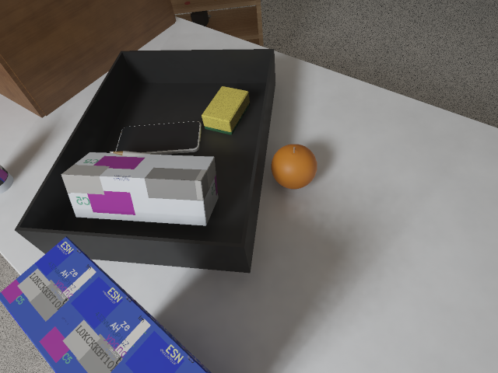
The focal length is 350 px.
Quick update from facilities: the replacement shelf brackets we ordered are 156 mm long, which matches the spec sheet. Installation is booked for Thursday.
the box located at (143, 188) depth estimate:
460 mm
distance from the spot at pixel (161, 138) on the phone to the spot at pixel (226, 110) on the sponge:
124 mm
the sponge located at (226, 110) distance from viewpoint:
604 mm
